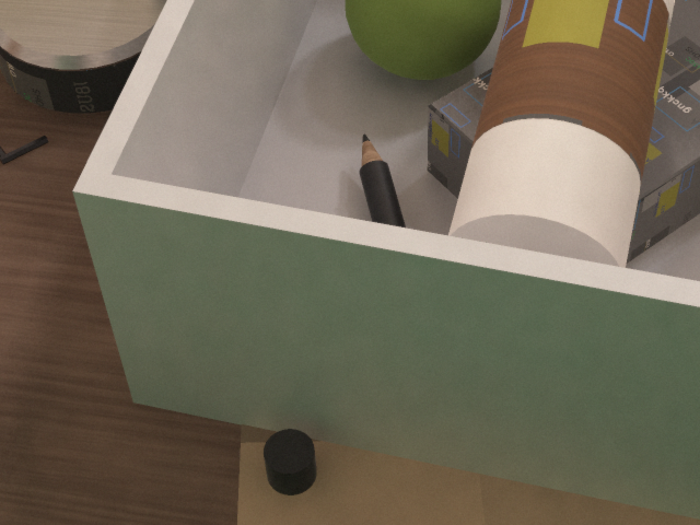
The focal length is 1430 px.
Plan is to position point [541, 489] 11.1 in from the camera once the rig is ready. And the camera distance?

19.7 in from the camera.

